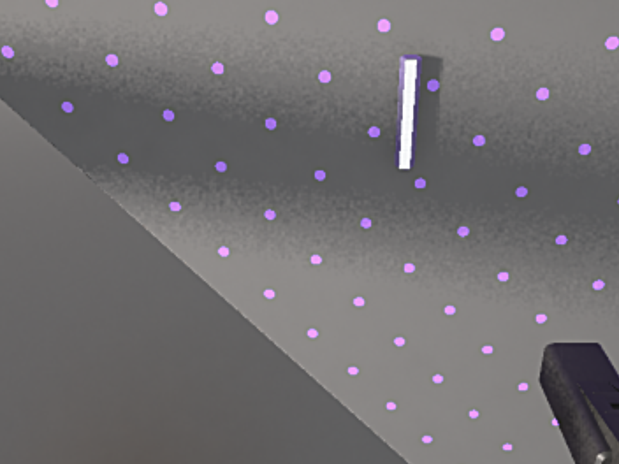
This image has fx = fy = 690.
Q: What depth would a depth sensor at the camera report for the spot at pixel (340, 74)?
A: 268 millimetres
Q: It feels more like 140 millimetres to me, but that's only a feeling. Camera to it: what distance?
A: 268 millimetres
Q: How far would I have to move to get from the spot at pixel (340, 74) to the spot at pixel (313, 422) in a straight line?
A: 1188 millimetres
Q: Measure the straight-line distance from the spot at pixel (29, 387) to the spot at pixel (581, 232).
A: 1344 millimetres
